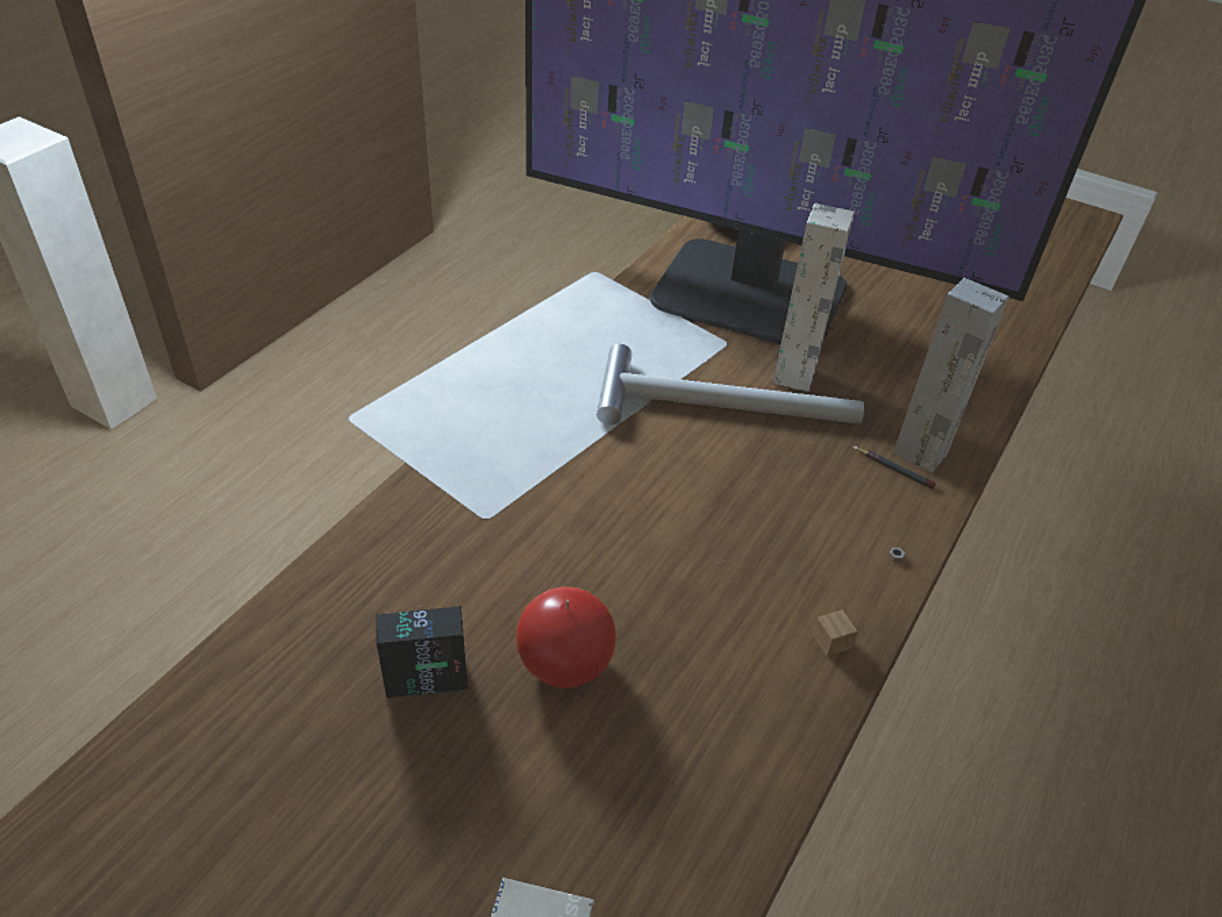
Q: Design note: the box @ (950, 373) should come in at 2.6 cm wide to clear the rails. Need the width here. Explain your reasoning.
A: Depth ~ 99.1 cm
Endpoints: (923, 365), (973, 385)
Size in the image = sqrt((973 - 923)**2 + (385 - 365)**2) = 54 px
Focal length ~ 1020 px
True size = depth * size in the image / focal length = 99.1 * 54 / 1020 = 5.2 cm
